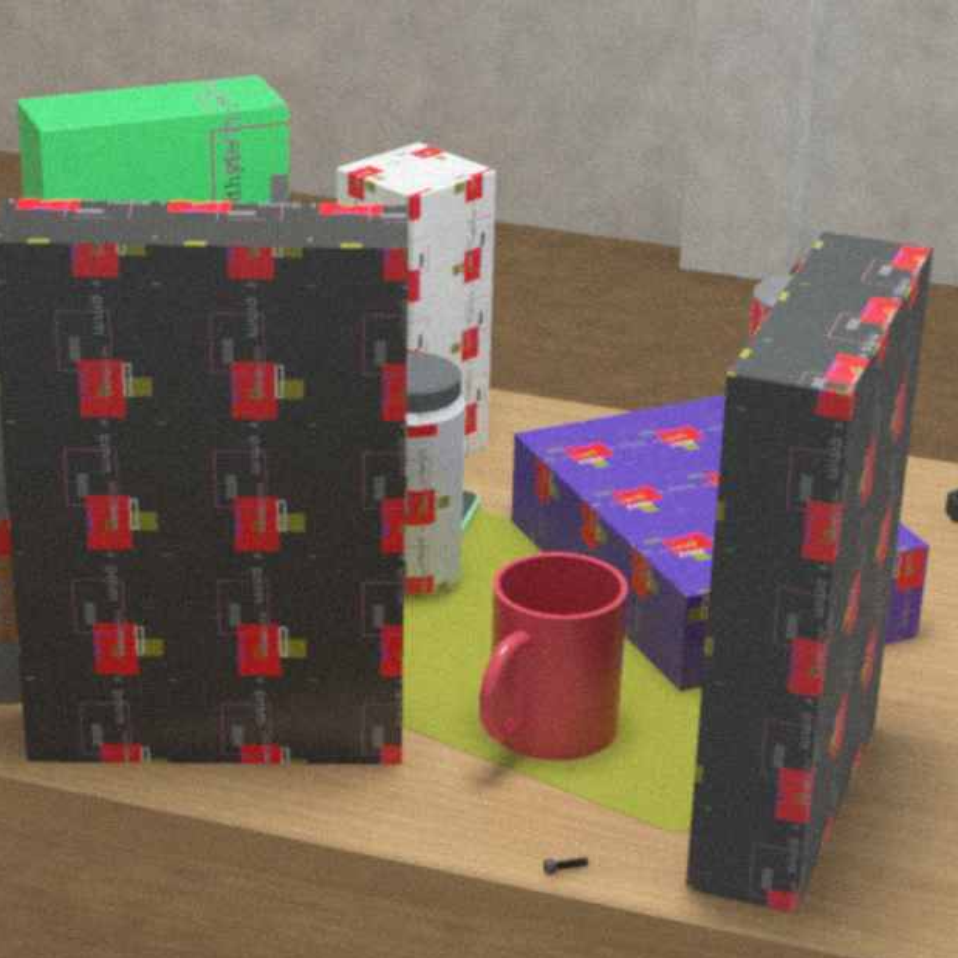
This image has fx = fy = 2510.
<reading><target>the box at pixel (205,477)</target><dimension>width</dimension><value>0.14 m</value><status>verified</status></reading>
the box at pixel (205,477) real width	0.14 m.
